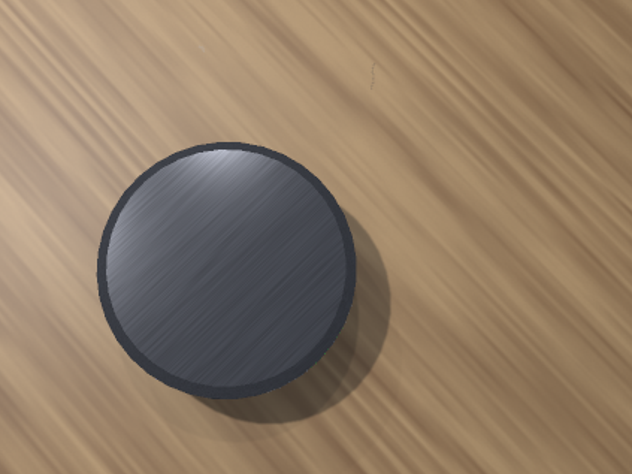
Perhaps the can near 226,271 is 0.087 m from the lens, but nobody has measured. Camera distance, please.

0.227 m

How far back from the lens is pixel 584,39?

0.289 m

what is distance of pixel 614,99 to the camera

0.285 m

